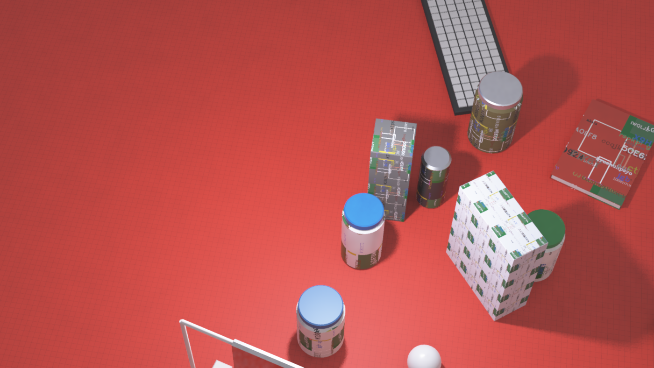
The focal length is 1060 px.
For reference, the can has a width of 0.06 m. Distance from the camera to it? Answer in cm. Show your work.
Actual size ≈ 6.0 cm (as stated)
Endpoints: (418, 175), (447, 179)
Size in the image = √((447 - 418)² + (179 - 175)²) = 29 px
Distance from the camera = focal length × actual size / size in the image = 1060 × 6.0 / 29 = 219.3 cm
